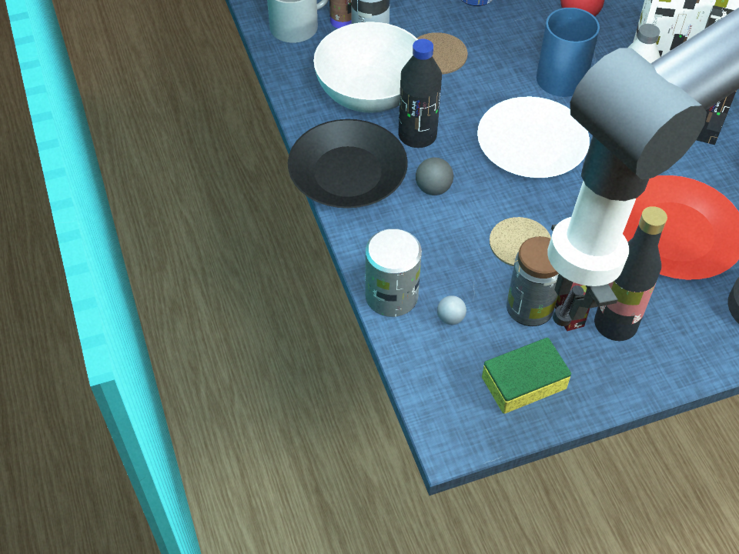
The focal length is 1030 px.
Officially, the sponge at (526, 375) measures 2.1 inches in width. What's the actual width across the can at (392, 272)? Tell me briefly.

The physical width of the can at (392, 272) comes out to 2.1 inches.

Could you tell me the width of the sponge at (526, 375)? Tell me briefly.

Measured across, the sponge at (526, 375) comes to 2.1 inches.

